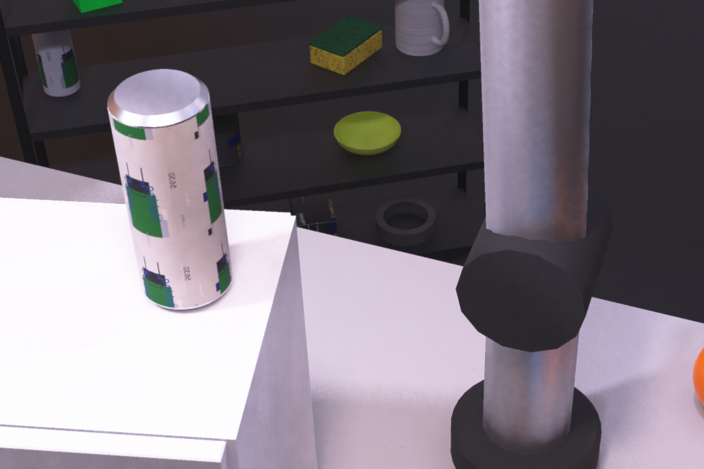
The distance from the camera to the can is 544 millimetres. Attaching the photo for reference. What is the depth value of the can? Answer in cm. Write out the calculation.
Depth = 54.4 cm (from the question)
There's nothing to calculate: the depth is 54.4 cm.
